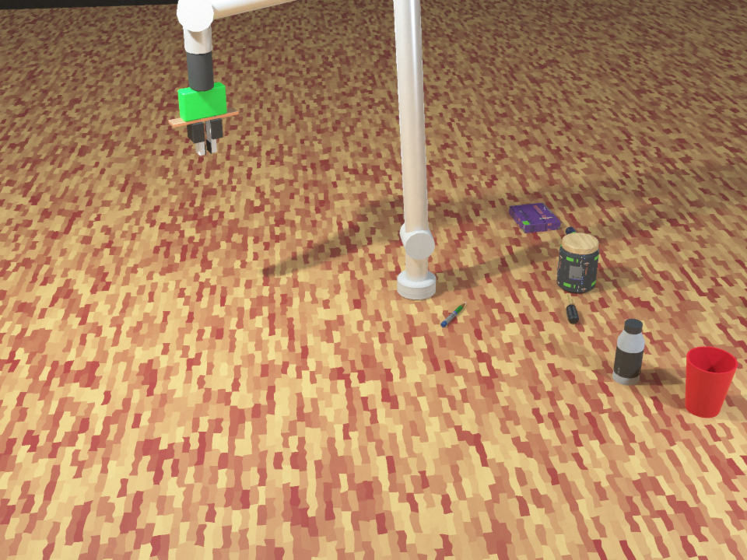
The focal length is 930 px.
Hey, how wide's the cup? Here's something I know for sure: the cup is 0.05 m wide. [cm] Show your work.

True size = 5.0 cm (given)
There's nothing to calculate: the width is 5.0 cm.
